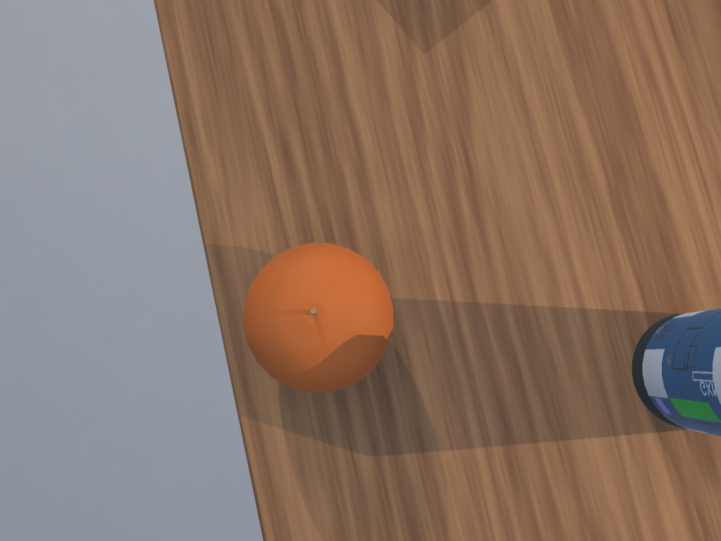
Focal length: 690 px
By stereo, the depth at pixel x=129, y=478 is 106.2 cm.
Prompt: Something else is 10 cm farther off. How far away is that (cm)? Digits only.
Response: 116.2

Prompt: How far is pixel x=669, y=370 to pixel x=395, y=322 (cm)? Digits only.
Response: 11.9

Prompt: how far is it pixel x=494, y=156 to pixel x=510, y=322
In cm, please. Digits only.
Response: 8

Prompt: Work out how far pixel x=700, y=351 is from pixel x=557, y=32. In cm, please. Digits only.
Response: 17.3

